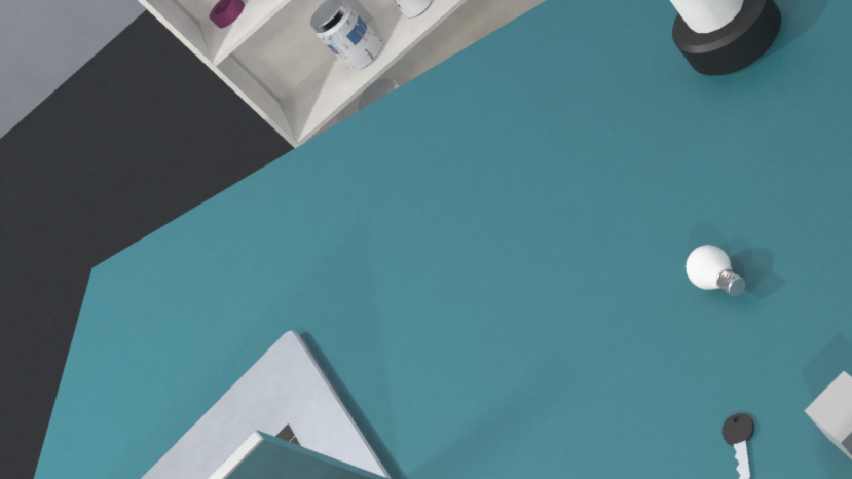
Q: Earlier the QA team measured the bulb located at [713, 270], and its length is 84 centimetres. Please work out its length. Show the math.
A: 84 centimetres can't be right, so I'll go by the picture.
Distance from the camera ≈ 82.0 cm
Endpoints: (692, 251), (737, 295)
Size in pixels = √((737 - 692)² + (295 - 251)²) = 63 px
Focal length ≈ 1260 px
Real size = distance from the camera · size in pixels / focal length = 82.0 · 63 / 1260 = 4.1 cm
